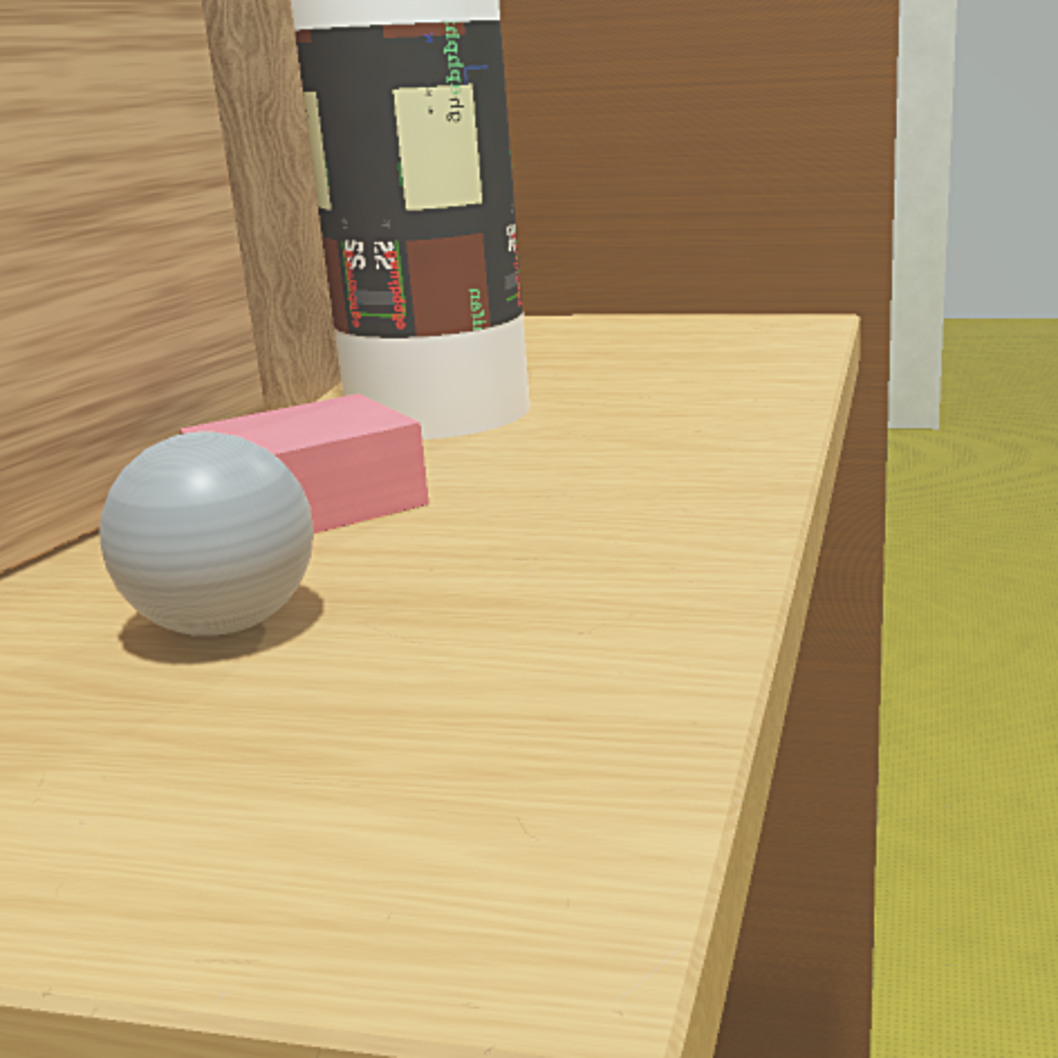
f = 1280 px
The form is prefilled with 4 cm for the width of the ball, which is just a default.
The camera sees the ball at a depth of 31 cm.
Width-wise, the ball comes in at 5 cm.
